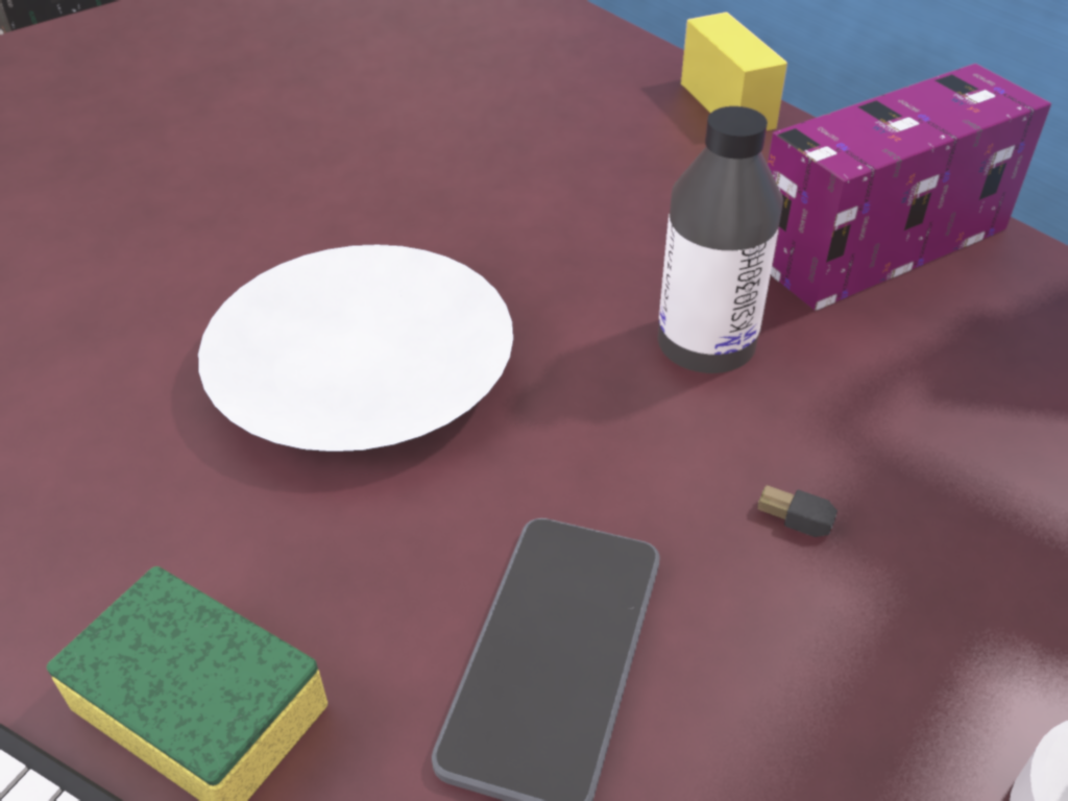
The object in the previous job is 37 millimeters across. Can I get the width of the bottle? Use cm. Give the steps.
Distance from the camera ≈ 57.1 cm
Endpoints: (668, 230), (774, 248)
Size in the image = √((774 − 668)² + (248 − 230)²) = 108 px
Focal length ≈ 1070 px
Real size = distance from the camera × size in the image / focal length = 57.1 × 108 / 1070 = 5.8 cm
